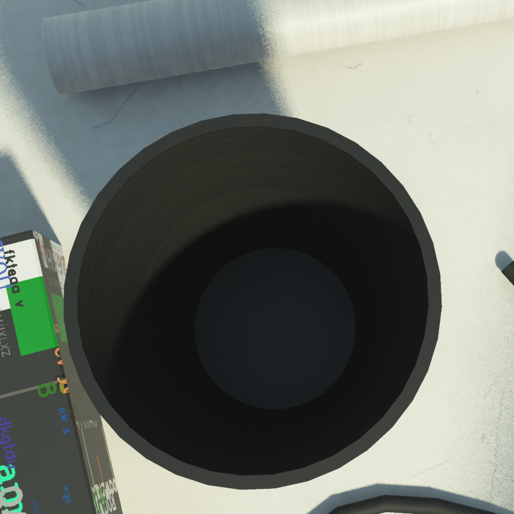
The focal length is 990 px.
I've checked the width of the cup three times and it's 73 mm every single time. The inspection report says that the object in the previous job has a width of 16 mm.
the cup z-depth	284 mm.
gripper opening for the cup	73 mm.
